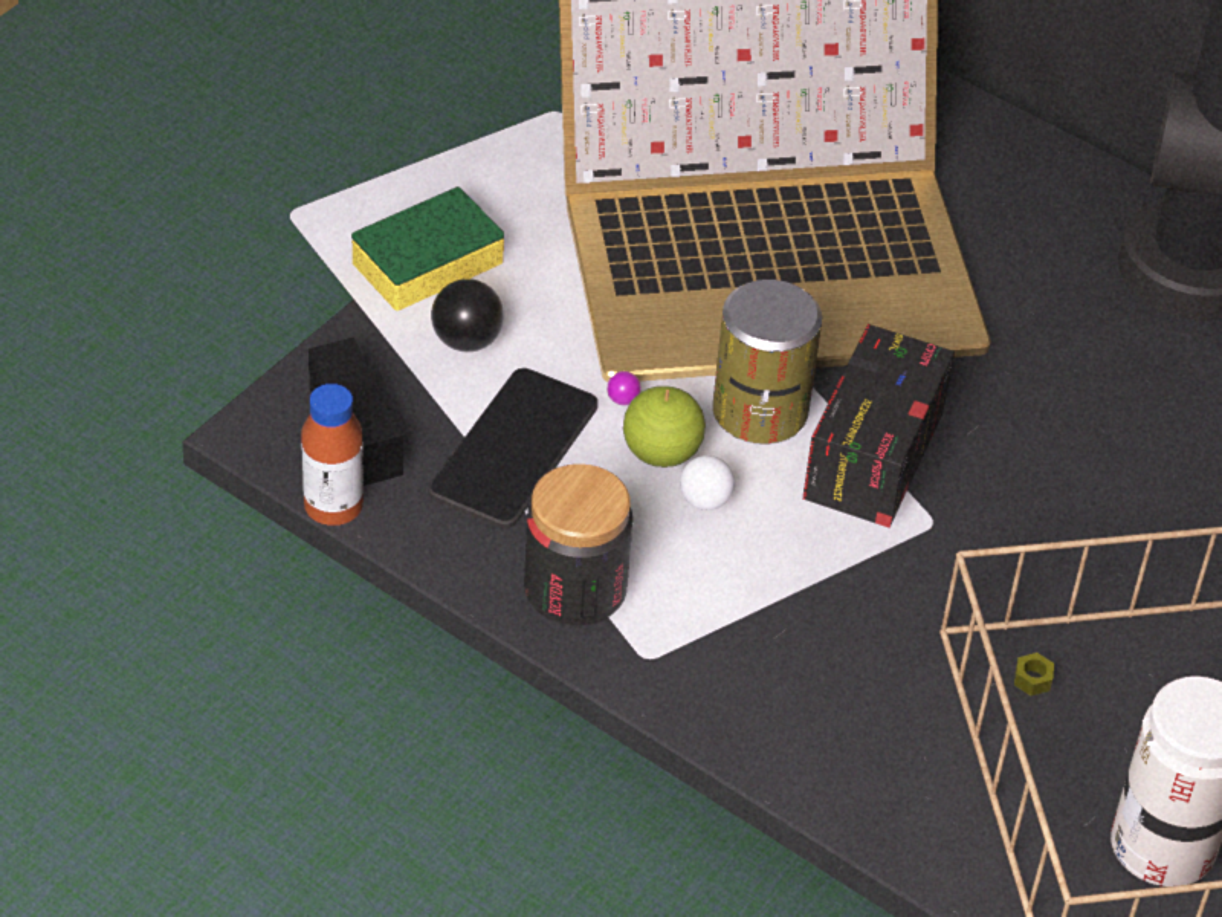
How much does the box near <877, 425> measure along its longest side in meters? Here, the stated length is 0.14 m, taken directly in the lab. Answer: 0.14
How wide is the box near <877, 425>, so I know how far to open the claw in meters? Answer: 0.08
